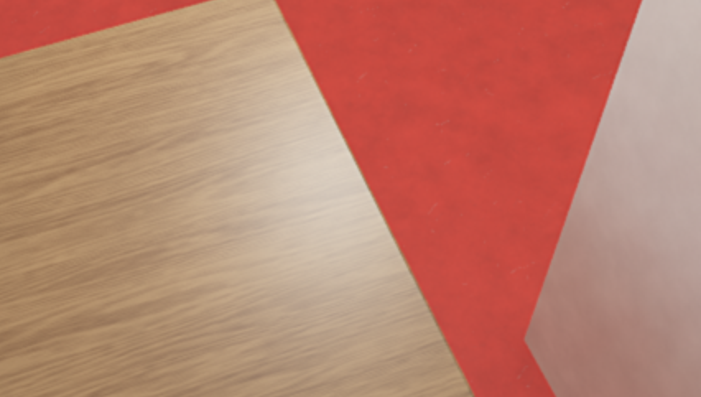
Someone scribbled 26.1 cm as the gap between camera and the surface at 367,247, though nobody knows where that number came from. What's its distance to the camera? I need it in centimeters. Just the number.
52.7

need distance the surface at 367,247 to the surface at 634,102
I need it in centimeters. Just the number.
48.7

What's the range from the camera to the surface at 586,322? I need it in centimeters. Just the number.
115.1

